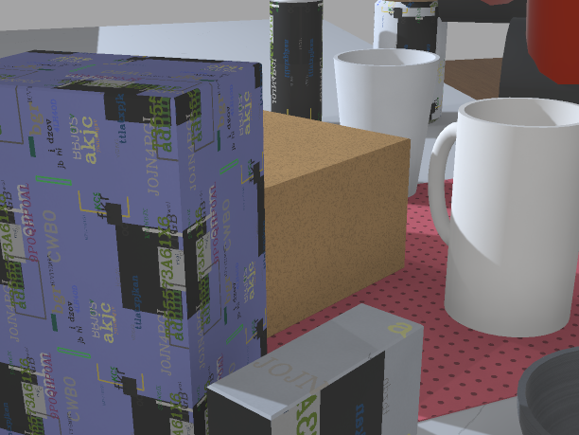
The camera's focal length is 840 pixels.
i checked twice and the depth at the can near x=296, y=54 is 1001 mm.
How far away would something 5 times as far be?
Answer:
5005 mm
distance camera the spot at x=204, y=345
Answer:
343 mm
